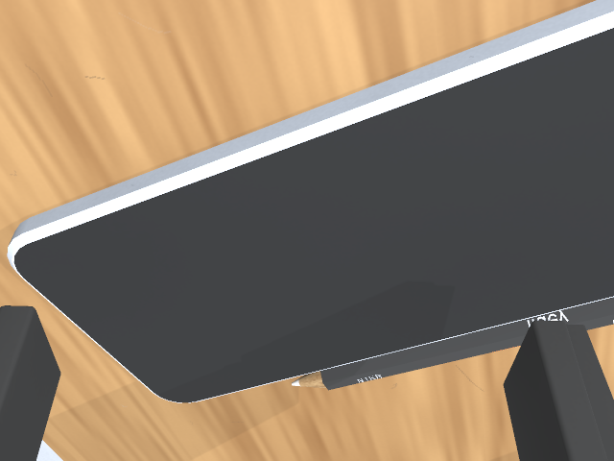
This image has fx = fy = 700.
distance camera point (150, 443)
Looks like 231 mm.
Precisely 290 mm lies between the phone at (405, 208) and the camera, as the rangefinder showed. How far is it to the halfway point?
It works out to 145 mm.
